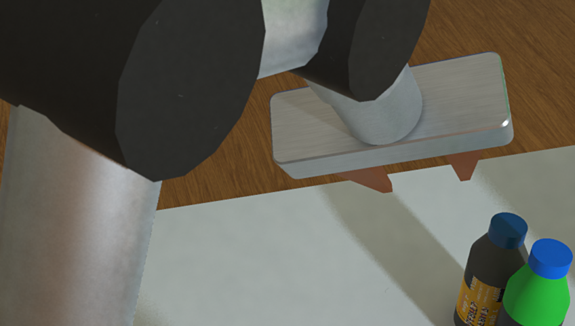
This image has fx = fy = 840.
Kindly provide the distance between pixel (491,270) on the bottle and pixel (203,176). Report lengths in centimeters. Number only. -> 167
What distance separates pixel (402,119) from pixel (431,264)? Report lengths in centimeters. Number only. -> 37
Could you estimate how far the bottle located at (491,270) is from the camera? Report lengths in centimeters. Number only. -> 68.8
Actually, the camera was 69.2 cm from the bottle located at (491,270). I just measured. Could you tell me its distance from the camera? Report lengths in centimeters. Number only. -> 69.2
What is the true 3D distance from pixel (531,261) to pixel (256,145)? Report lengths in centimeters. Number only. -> 183.7
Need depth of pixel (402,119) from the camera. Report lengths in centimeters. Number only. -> 47.3
